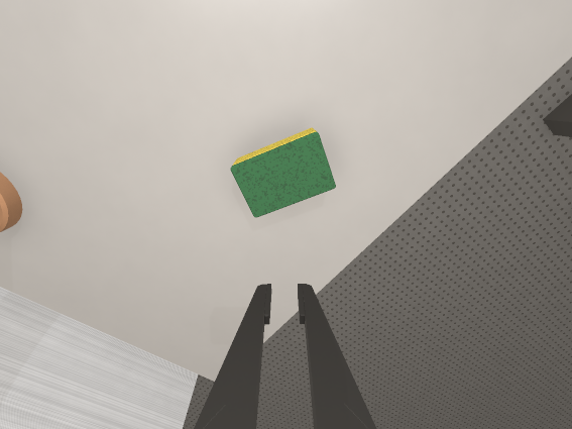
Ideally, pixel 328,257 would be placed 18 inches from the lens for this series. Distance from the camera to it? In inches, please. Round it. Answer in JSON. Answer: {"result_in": 13}
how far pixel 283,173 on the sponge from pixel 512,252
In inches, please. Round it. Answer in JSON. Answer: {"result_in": 66}
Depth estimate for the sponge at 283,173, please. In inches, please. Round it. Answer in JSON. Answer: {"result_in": 10}
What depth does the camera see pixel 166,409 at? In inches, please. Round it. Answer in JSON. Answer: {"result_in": 19}
